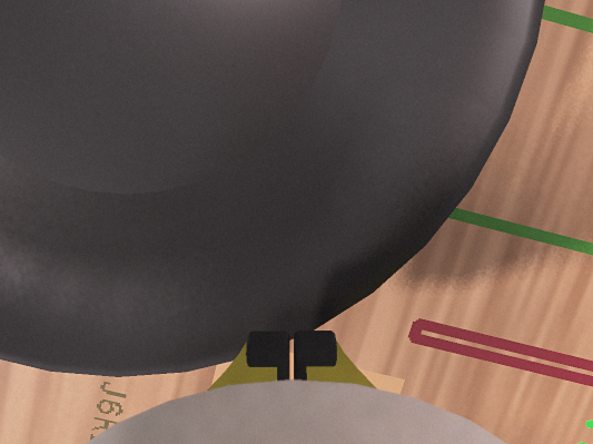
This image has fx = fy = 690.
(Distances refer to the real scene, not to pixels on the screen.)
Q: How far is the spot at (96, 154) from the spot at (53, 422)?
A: 0.079 metres
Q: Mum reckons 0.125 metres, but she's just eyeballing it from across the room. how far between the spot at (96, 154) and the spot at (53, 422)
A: 0.079 metres
